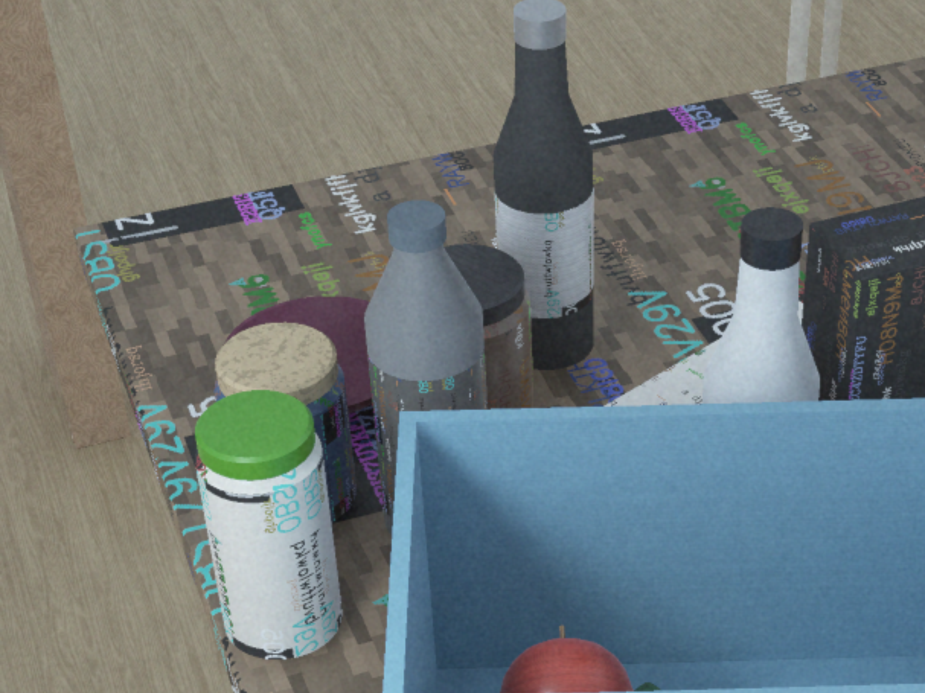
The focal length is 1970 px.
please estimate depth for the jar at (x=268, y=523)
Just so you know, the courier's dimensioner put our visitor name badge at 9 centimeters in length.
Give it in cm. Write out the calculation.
Physical span ≈ 14.7 cm
Opposite edges: (246, 392), (295, 657)
Span in the image = √((295 - 246)² + (657 - 392)²) = 269 px
Depth = focal length · physical span / span in the image = 1970 · 14.7 / 269 = 107.7 cm
